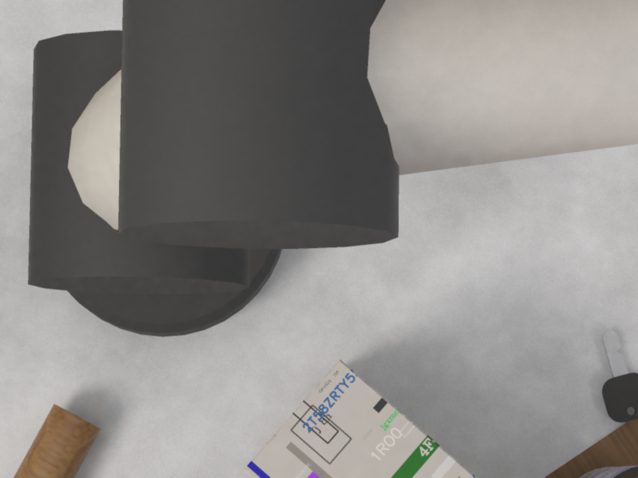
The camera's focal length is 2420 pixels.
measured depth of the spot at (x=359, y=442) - 104.6 cm
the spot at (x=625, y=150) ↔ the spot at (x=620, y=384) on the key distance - 11.2 cm
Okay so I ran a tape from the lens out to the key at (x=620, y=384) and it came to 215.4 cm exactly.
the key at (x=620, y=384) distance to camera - 215.4 cm
